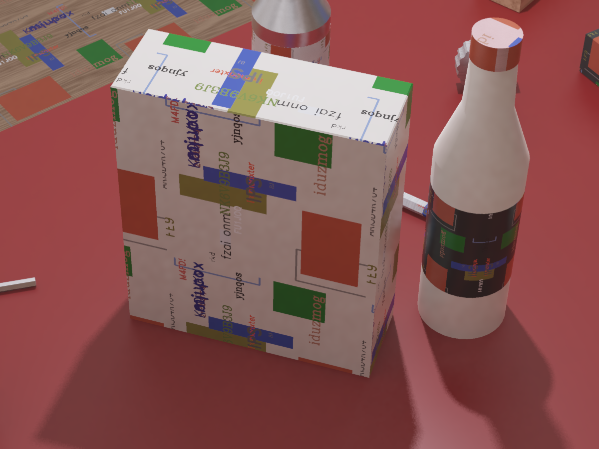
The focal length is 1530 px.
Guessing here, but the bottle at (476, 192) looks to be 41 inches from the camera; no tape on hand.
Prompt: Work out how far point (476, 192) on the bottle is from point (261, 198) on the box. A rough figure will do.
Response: 5 inches.

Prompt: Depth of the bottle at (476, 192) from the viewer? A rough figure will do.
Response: 37 inches.

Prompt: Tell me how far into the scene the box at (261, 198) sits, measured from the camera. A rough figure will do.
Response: 36 inches.

